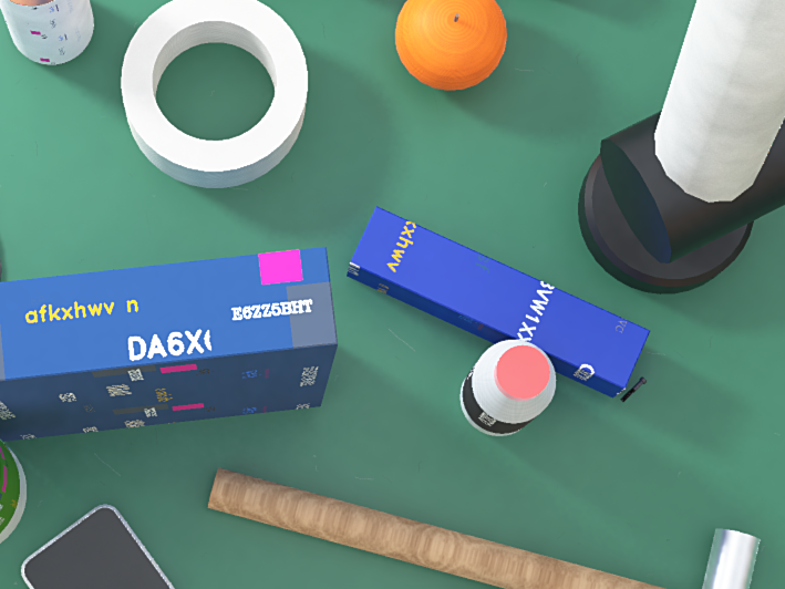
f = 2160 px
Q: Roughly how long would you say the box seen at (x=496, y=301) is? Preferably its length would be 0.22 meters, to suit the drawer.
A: 0.18 meters
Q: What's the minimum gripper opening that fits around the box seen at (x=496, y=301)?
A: 0.05 meters
